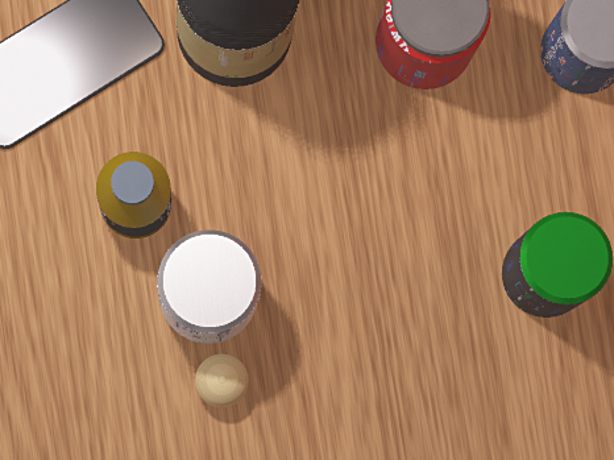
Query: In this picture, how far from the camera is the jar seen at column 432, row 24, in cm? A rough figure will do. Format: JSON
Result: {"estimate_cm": 191}
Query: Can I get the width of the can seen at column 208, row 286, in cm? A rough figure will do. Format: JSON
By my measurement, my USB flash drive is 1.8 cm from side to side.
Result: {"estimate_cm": 7}
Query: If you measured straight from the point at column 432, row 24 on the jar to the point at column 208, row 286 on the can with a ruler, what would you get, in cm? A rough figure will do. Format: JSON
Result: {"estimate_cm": 24}
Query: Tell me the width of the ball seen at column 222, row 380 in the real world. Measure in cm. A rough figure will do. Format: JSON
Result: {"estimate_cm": 4}
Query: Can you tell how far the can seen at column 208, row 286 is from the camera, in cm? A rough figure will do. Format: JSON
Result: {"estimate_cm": 192}
